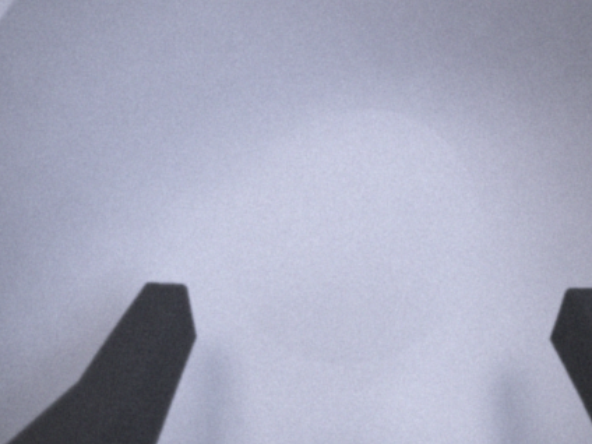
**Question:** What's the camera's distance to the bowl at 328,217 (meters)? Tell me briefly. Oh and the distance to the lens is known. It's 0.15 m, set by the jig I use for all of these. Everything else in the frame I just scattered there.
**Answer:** 0.15 m from the camera.

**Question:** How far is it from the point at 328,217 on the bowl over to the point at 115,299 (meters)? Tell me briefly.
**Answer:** Straight line: 0.072 m.

